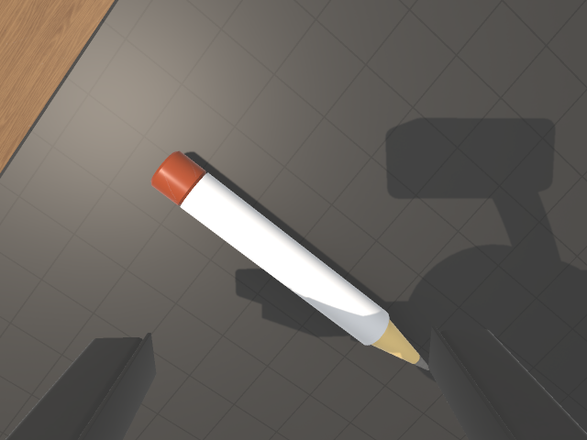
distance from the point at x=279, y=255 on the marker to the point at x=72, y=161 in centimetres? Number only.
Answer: 8.3
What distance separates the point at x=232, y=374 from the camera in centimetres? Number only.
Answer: 16.1
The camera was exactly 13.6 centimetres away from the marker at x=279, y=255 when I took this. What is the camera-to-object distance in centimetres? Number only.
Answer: 13.6
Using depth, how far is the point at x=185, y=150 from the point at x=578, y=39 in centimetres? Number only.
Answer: 15
